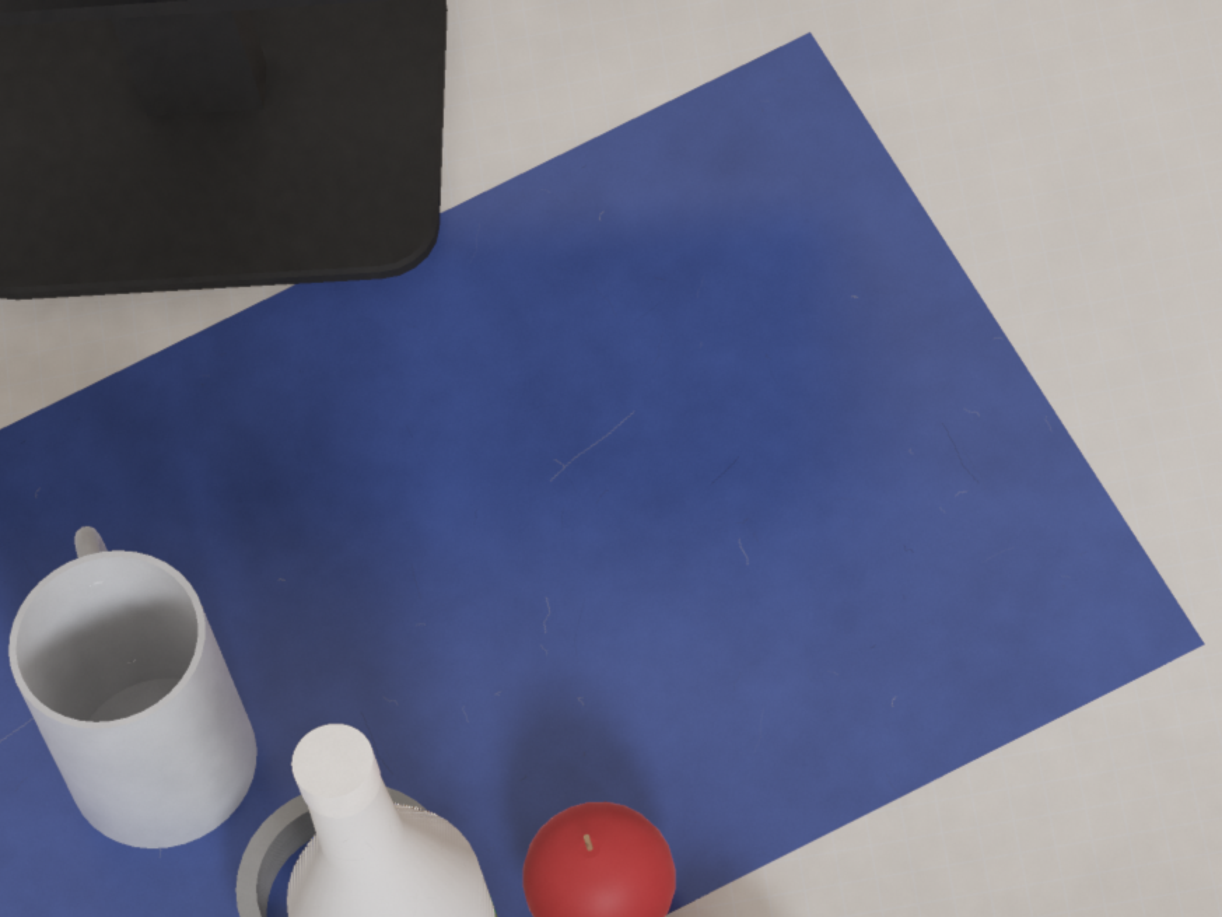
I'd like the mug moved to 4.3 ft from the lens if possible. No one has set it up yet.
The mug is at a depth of 7.5 ft.
